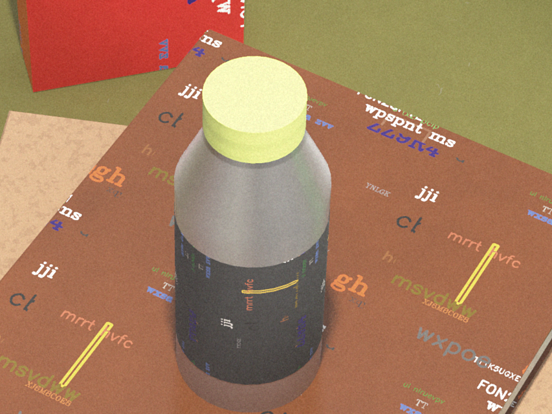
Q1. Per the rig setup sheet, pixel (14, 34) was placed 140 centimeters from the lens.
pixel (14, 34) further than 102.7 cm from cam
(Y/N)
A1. Y.

